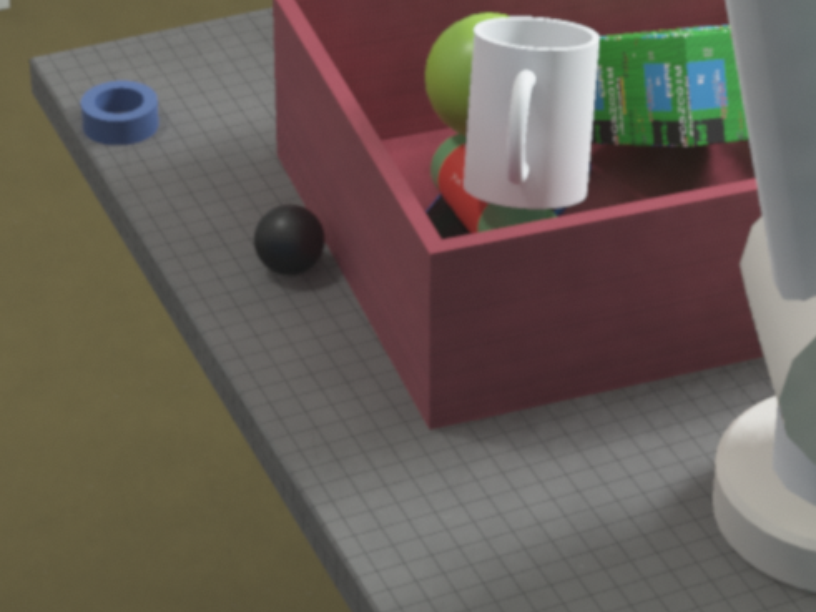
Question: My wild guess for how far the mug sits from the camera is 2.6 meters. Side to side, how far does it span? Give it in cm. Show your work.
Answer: Depth ≈ 171.7 cm
Opposite edges: (469, 108), (590, 117)
Size in pixels = √((590 - 469)² + (117 - 108)²) = 121 px
Focal length ≈ 2980 px
Real size = depth × size in pixels / focal length = 171.7 × 121 / 2980 = 7.0 cm
